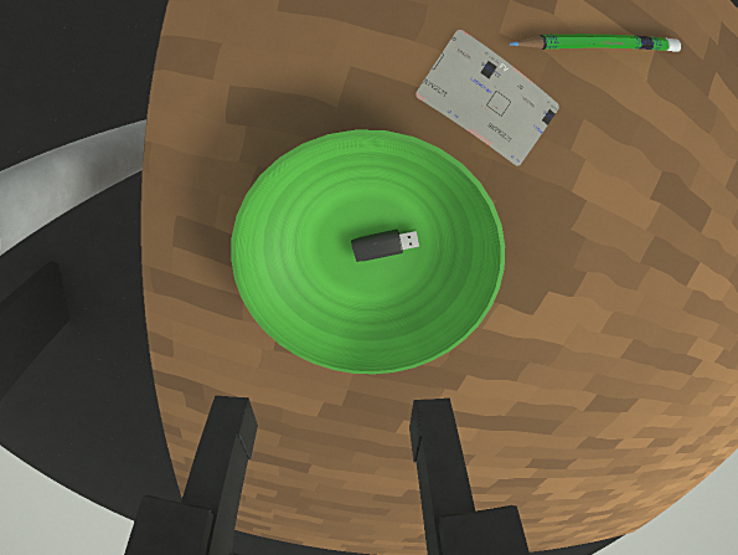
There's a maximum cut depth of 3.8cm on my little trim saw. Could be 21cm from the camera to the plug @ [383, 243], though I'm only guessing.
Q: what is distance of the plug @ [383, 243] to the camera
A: 24.4cm
